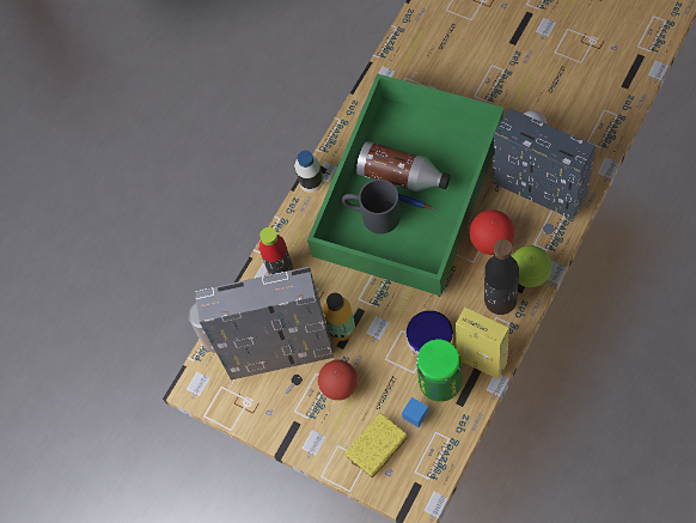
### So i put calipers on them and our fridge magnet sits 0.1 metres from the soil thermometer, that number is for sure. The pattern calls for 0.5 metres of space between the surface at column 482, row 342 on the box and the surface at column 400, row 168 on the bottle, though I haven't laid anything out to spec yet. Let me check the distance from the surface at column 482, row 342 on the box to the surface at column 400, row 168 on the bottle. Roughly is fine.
approx 0.4 metres

